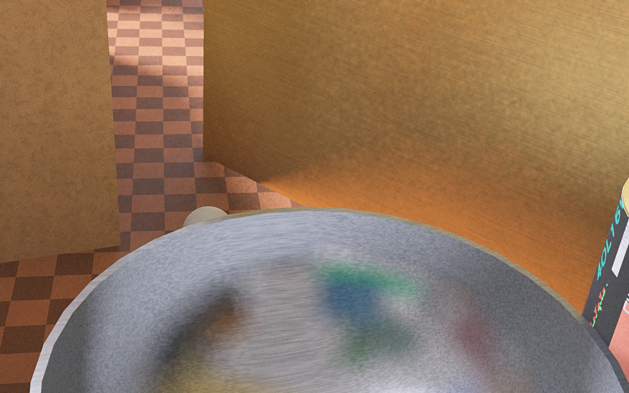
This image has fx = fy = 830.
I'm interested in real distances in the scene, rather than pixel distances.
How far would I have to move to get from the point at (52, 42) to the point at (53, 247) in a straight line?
4 inches

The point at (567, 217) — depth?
13.5 inches

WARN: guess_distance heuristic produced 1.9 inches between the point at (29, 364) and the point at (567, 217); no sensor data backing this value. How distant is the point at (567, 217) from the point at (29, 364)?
8.9 inches

